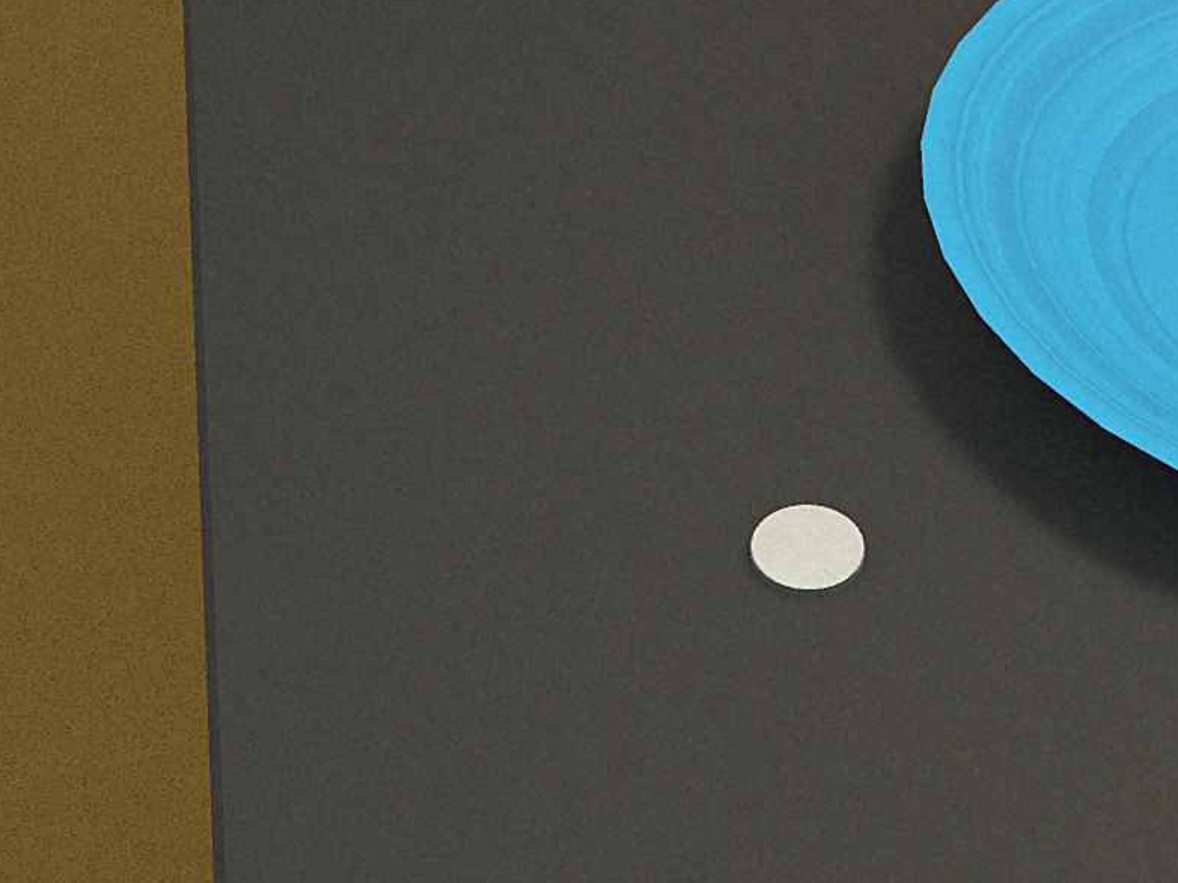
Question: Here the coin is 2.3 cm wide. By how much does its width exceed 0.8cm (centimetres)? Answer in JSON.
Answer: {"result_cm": 1.5}

